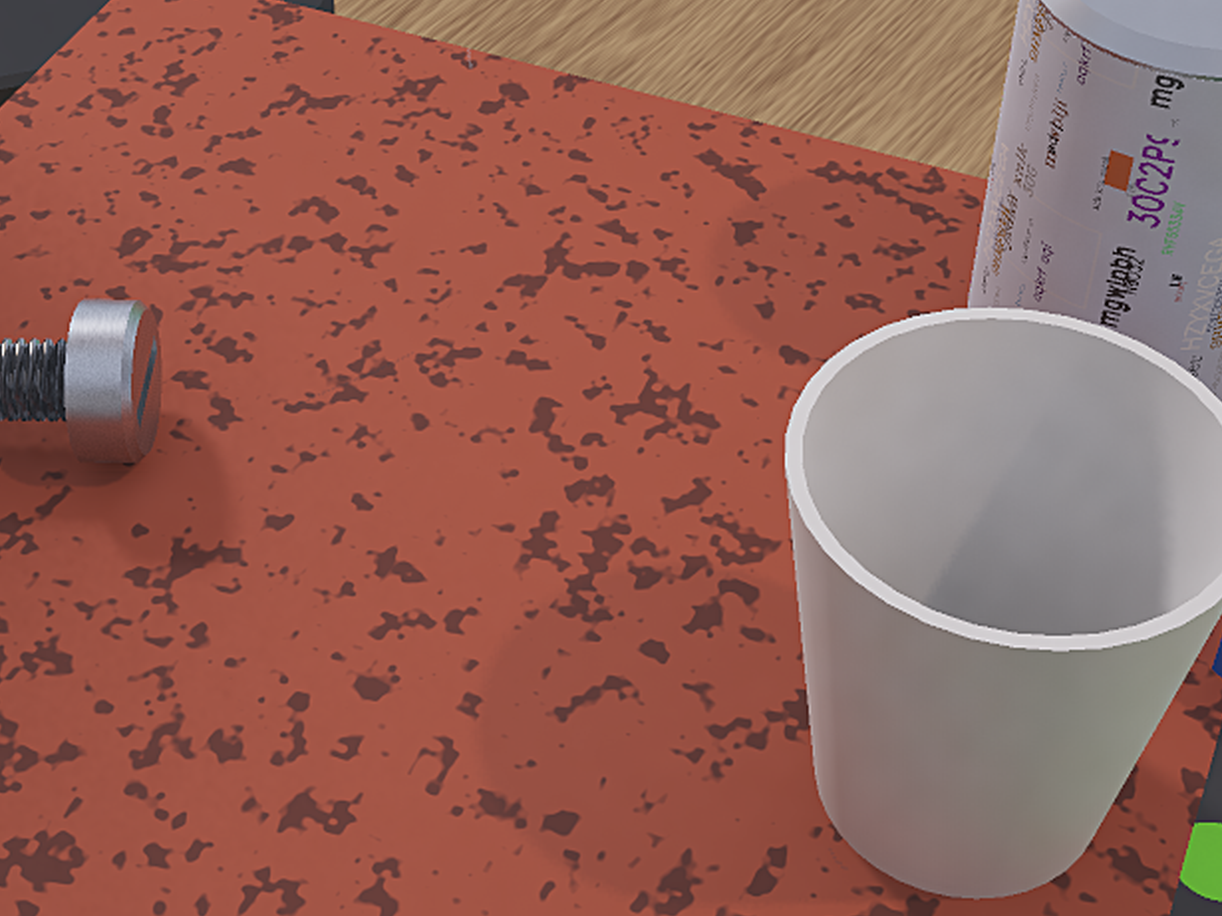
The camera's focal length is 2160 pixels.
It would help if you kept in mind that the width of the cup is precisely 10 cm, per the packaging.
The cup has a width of 10 cm.
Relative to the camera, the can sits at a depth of 58 cm.
